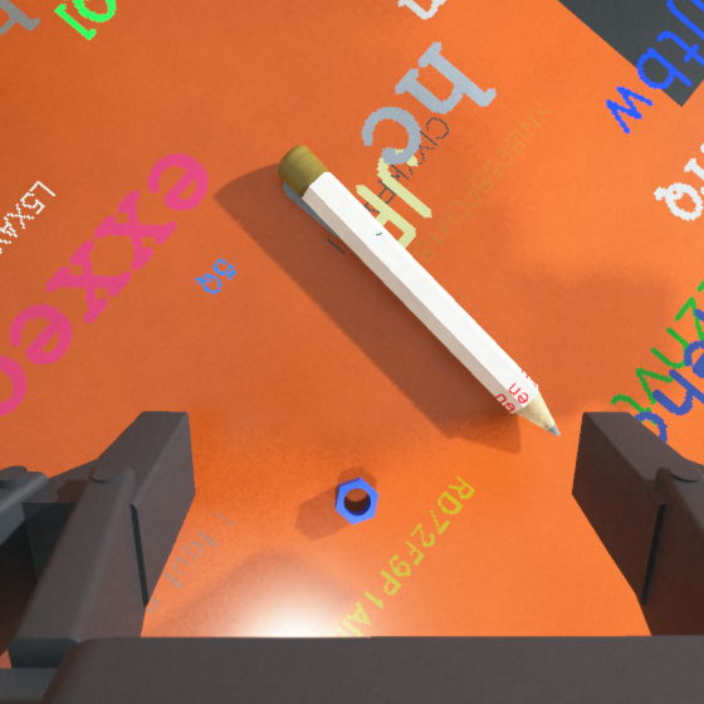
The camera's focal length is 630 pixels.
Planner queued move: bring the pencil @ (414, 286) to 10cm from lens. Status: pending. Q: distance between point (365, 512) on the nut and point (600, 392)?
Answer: Approximately 6.9cm.
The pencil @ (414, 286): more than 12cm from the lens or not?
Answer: Yes.
